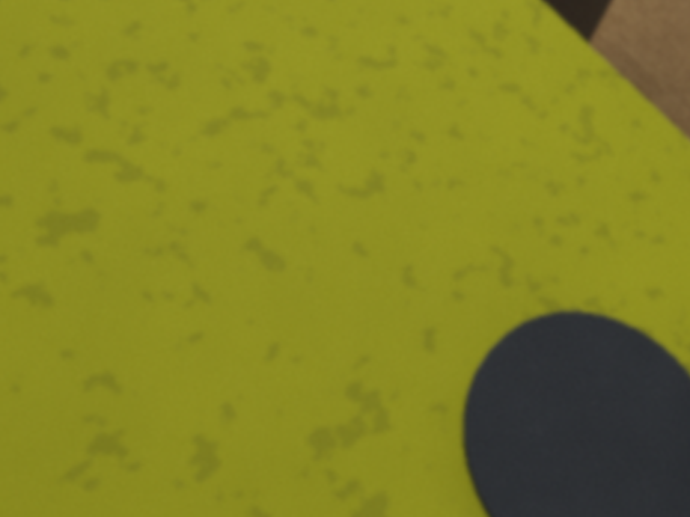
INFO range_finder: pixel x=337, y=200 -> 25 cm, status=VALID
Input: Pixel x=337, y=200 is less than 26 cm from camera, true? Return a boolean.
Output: True
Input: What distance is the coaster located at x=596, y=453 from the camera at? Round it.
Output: Around 20 cm
